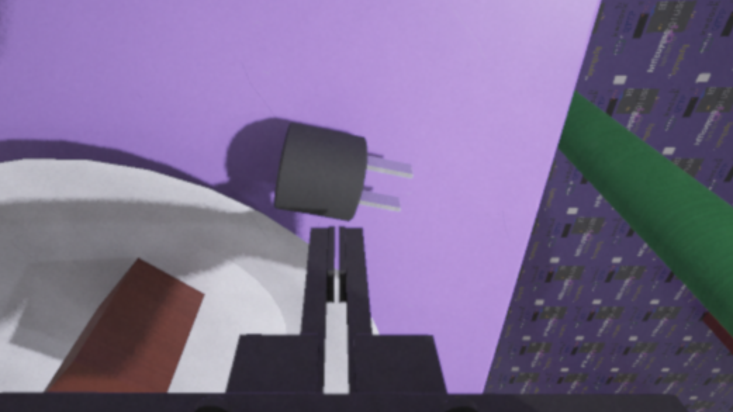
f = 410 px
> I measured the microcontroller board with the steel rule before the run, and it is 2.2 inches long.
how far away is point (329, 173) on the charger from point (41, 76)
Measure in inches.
3.7
